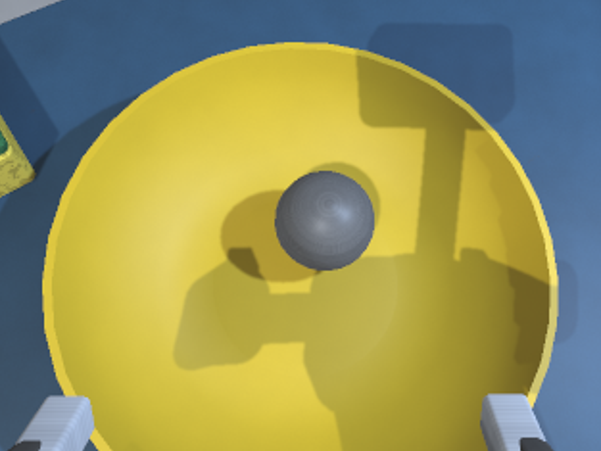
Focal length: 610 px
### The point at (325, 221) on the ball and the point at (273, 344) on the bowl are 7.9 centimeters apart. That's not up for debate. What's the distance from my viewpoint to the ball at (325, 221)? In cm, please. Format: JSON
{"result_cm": 30.2}

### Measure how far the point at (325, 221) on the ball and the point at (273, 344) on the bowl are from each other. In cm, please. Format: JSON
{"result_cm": 7.9}

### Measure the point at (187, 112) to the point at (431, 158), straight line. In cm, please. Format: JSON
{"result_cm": 14.1}

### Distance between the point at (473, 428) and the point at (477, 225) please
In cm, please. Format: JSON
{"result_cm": 11}

